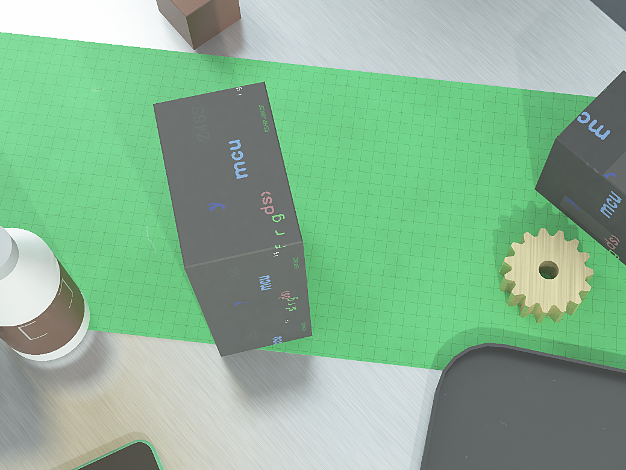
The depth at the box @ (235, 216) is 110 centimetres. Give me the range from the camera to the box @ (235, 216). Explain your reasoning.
Depth = 110.0 cm (as stated)
There's nothing to calculate: the depth is 110.0 cm.
